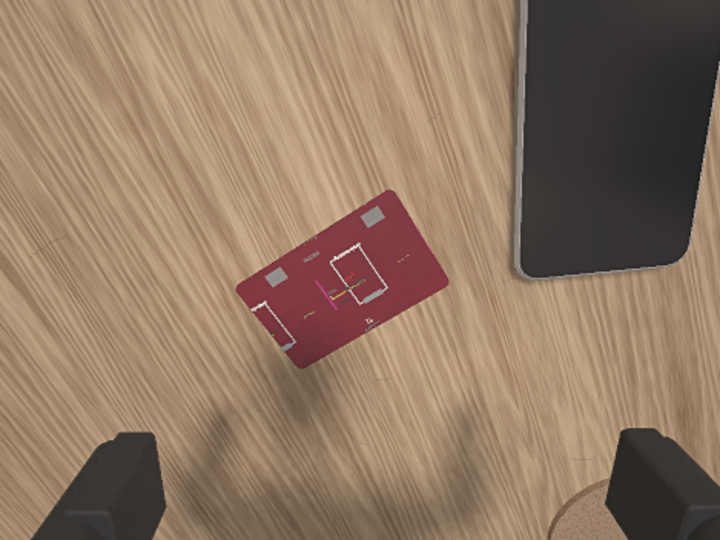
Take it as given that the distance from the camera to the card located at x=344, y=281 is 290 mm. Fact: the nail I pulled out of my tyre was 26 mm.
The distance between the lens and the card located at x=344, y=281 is 290 mm.
